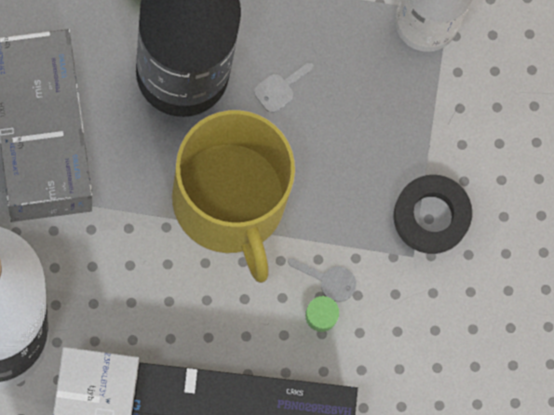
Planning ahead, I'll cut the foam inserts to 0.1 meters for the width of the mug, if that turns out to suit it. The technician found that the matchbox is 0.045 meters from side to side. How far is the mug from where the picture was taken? Around 2.39 meters.
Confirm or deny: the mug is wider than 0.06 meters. yes
